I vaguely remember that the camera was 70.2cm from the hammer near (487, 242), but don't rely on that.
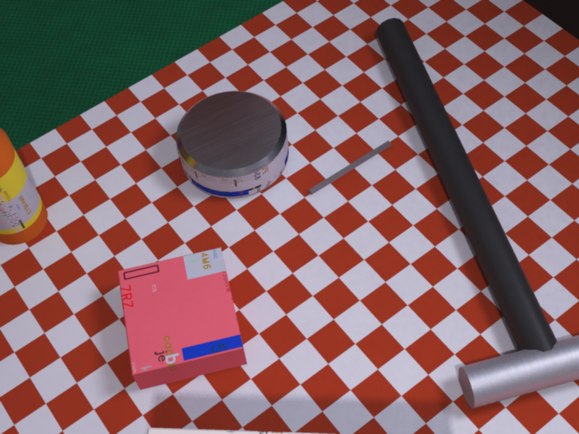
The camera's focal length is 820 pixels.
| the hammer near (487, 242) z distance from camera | 57cm |
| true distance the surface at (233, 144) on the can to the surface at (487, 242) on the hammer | 19.9cm |
